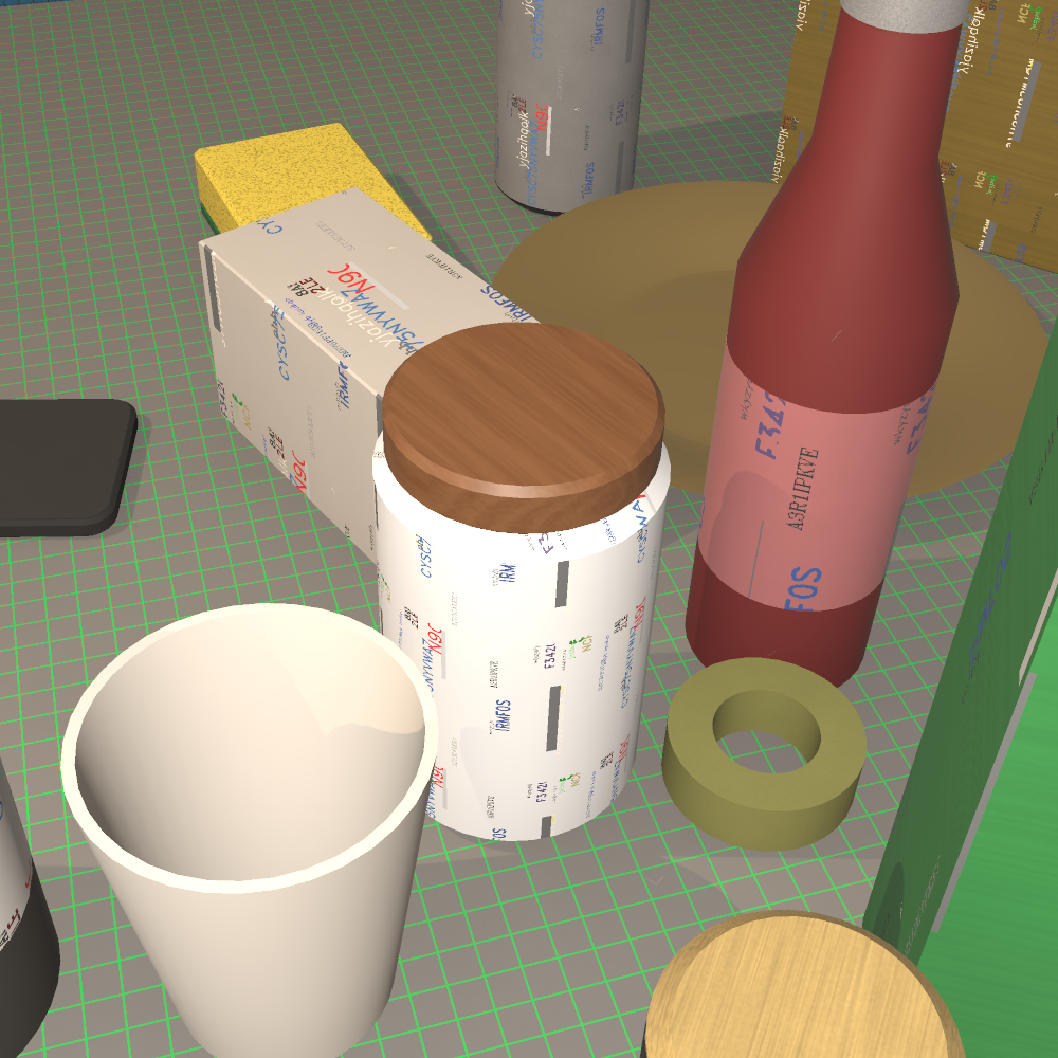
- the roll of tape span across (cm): 5.7
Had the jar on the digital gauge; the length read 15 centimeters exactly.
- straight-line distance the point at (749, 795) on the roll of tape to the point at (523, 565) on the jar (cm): 12
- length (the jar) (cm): 15
